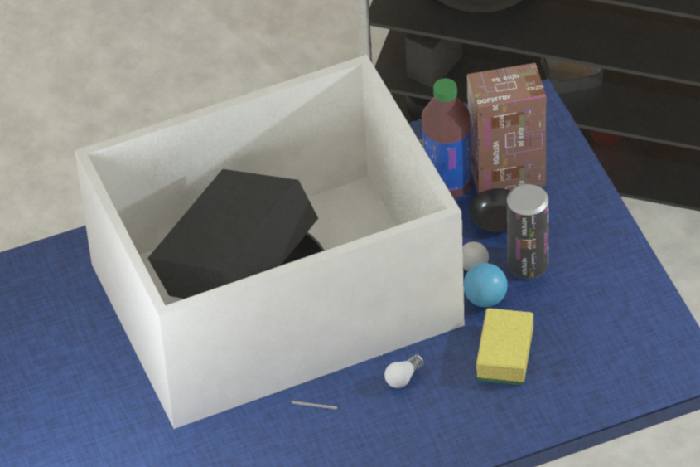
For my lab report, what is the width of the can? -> 0.05 metres.
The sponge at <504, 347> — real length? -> 0.1 metres.
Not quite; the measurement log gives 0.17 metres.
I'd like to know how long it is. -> 0.17 metres.
